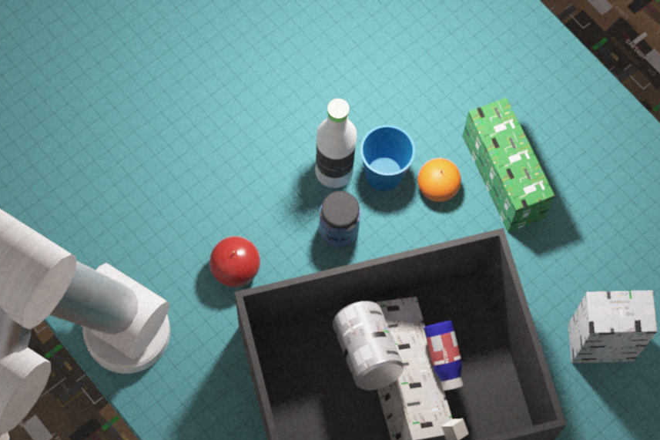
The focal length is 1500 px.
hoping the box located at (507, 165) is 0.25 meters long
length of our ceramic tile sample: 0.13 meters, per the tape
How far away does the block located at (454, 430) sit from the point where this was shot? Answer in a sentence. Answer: I'd say 2.14 meters.
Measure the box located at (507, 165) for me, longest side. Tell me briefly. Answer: 0.2 meters end to end.
